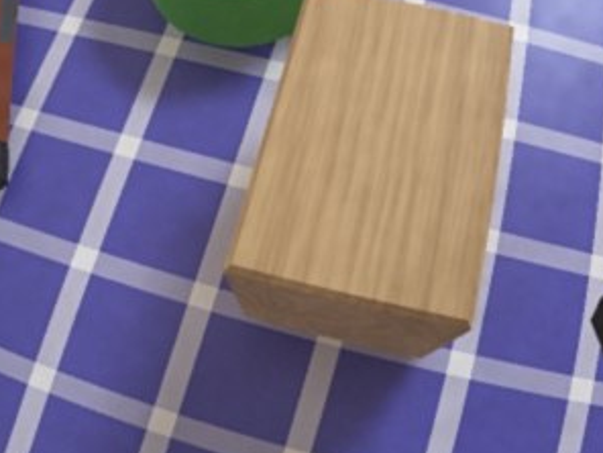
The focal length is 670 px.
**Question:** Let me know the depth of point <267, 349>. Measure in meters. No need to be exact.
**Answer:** approx. 0.16 m

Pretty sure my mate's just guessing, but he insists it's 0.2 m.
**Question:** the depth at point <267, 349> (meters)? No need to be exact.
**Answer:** approx. 0.16 m

